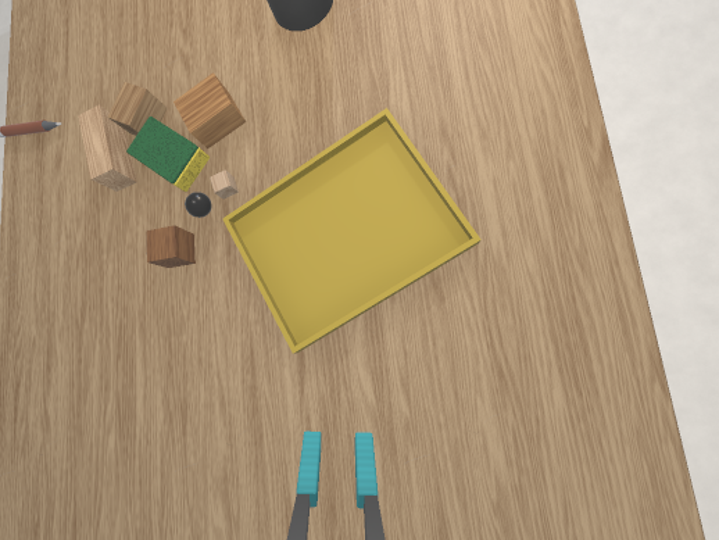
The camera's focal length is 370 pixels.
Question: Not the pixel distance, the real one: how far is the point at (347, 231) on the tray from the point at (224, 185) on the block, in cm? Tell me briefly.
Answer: Around 16.3 cm.

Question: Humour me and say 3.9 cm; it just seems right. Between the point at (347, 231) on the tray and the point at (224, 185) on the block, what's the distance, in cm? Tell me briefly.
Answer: About 16.3 cm, straight-line.

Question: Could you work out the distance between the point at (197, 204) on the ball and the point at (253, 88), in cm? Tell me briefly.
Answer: Looks like 17.7 cm.

